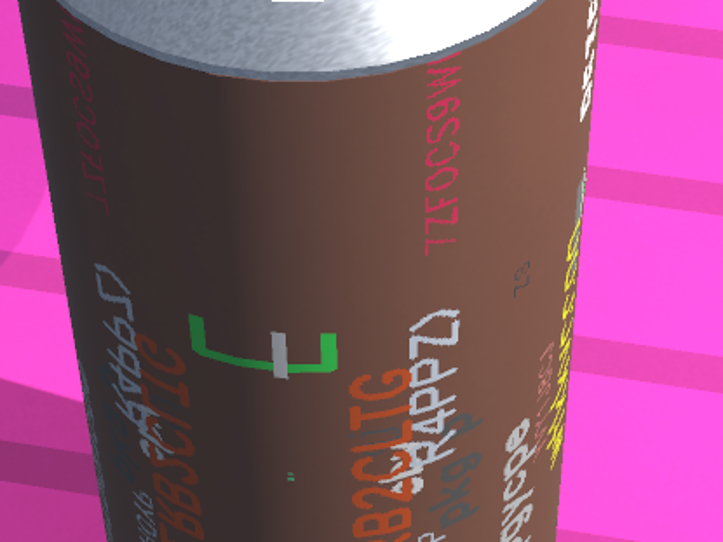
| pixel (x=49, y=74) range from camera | 206 millimetres. |
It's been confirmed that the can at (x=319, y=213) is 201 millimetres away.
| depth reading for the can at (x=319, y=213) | 201 millimetres. |
